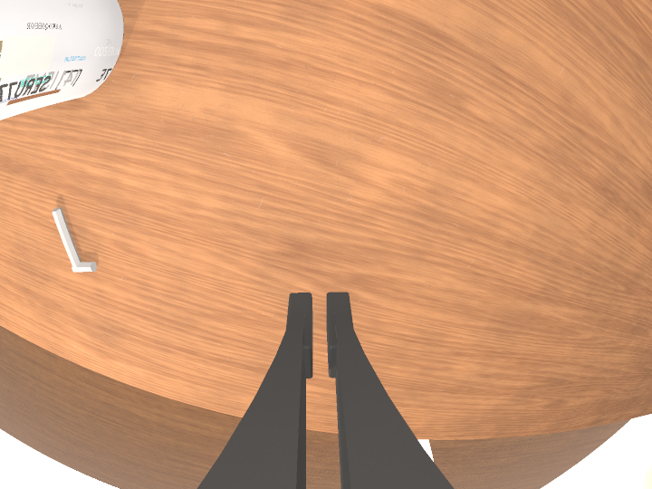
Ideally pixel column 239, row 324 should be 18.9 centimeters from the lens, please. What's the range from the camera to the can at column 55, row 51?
9.1 centimeters
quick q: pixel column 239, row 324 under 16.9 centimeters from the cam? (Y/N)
N
